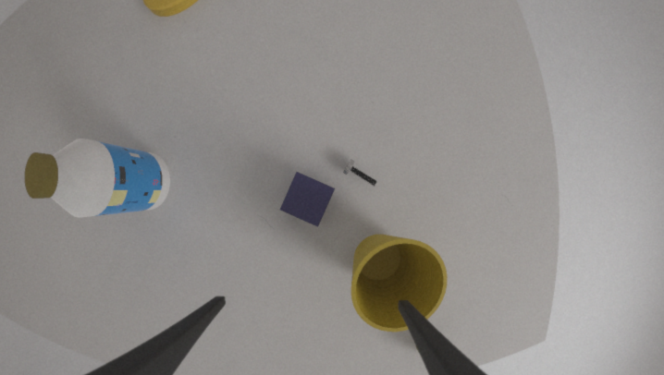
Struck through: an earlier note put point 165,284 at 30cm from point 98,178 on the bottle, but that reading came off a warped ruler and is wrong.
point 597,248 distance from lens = 90.2cm
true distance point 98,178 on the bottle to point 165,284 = 15cm
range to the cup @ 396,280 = 23.7cm
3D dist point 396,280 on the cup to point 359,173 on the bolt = 10.2cm
